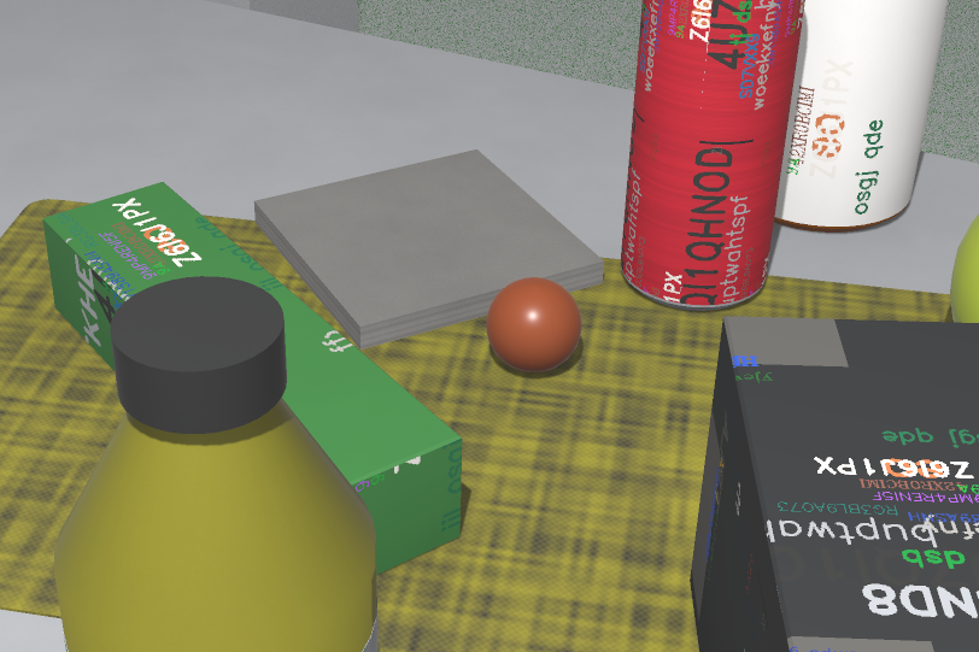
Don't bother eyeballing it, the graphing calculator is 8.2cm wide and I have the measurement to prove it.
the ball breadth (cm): 3.1
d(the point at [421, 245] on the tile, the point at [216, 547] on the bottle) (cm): 33.2
